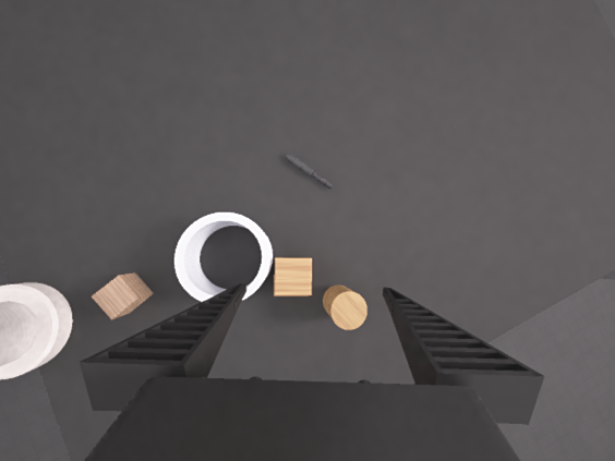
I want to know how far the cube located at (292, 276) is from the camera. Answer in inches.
approx. 10.7 in

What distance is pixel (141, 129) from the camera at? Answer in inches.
approx. 12.2 in

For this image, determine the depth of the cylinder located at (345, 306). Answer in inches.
approx. 10.2 in

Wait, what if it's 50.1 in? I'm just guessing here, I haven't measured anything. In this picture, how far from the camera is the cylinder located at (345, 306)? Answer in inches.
approx. 10.2 in

